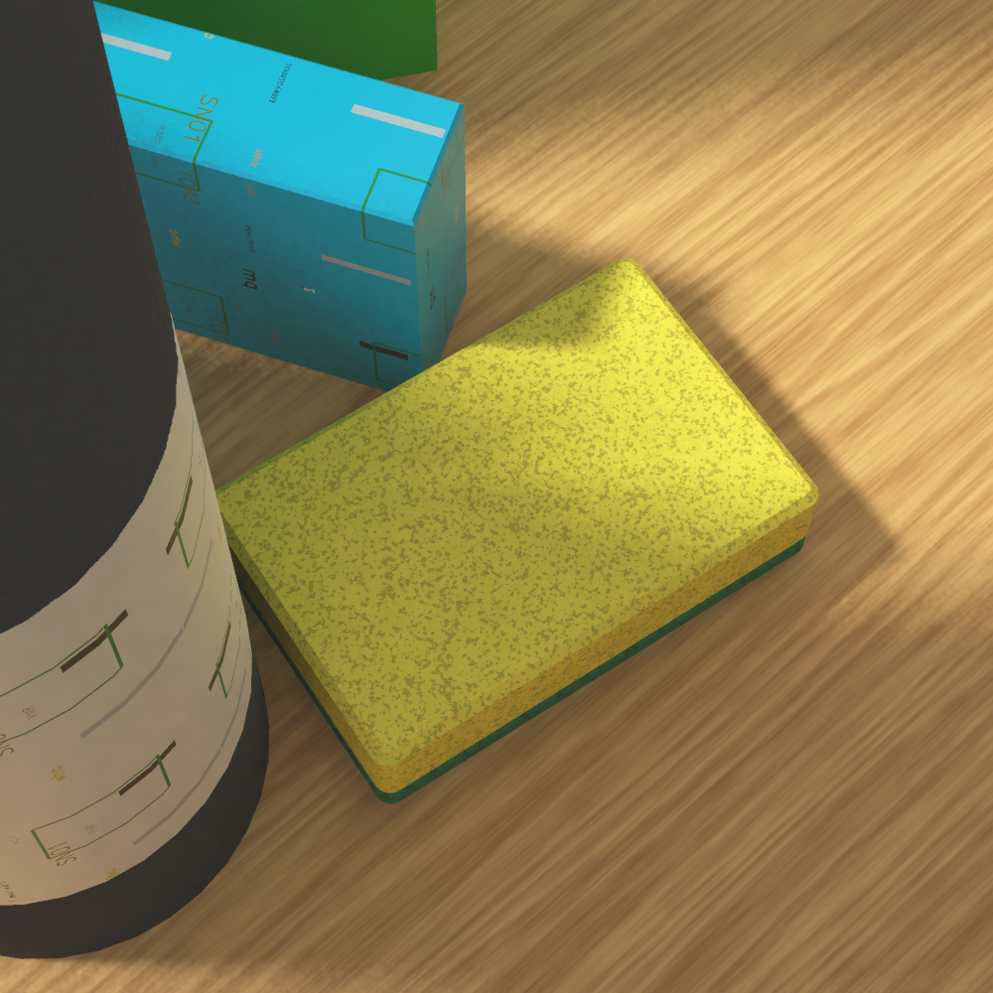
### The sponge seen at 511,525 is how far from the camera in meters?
0.45 m.

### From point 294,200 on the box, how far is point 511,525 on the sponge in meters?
0.078 m.

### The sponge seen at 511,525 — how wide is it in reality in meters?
0.073 m.

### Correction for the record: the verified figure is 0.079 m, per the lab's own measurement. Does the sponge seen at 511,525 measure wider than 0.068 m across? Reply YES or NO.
YES.

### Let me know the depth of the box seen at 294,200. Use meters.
0.468 m.

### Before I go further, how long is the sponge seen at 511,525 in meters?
0.118 m.

